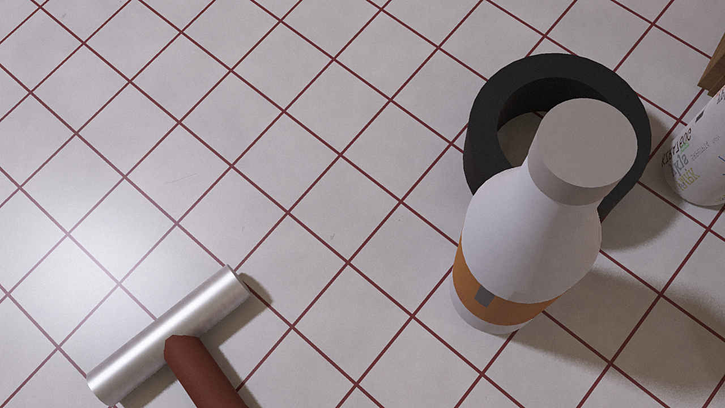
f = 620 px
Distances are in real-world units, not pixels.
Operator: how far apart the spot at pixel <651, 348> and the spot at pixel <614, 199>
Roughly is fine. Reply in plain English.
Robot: About 10 centimeters, straight-line.
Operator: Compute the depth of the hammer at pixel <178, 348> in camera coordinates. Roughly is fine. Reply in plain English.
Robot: I'd say 39 centimeters.
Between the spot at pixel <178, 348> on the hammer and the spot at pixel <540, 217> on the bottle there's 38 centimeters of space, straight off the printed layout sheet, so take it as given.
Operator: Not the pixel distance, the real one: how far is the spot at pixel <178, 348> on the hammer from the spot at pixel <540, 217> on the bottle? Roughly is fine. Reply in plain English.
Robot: 38 centimeters, as you mentioned.
